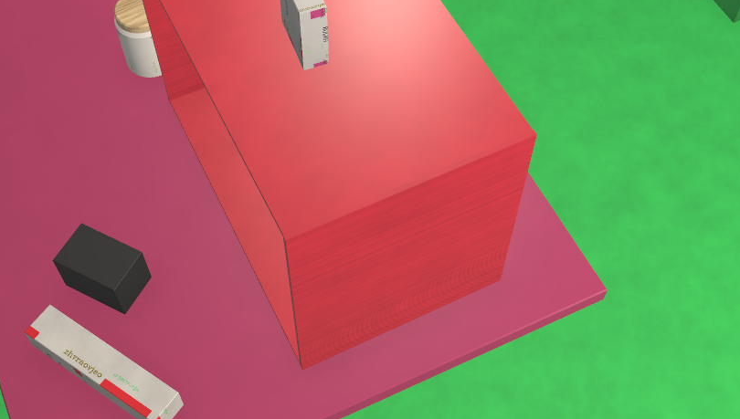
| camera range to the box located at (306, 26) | 40.2 inches |
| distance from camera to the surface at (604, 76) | 89.9 inches |
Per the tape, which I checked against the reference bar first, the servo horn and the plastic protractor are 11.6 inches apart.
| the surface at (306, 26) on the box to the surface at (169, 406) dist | 18.8 inches |
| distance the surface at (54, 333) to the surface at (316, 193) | 16.9 inches |
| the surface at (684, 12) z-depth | 93.9 inches |
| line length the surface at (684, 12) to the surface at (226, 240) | 58.6 inches |
